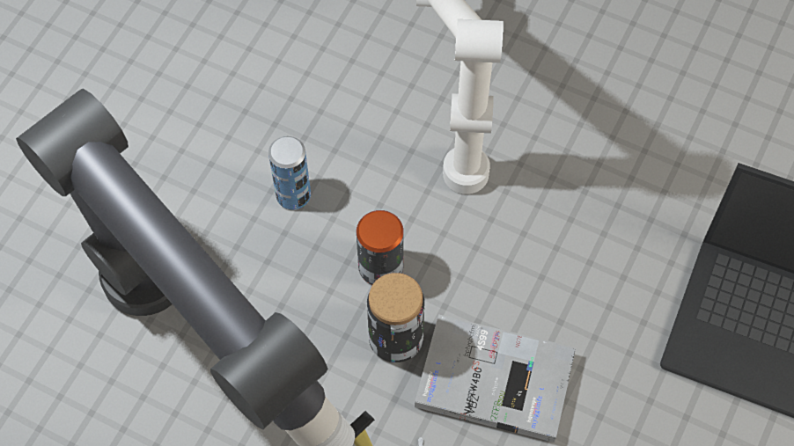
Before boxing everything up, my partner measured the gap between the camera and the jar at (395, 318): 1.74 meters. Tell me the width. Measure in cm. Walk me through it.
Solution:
Distance from the camera = 174.0 cm (from the question)
Edge pixels: (368, 317), (423, 317)
Span in the image = 423 - 368 = 55 px
Focal length ~ 1310 px
Actual span = distance from the camera * span in the image / focal length = 174.0 * 55 / 1310 = 7.3 cm
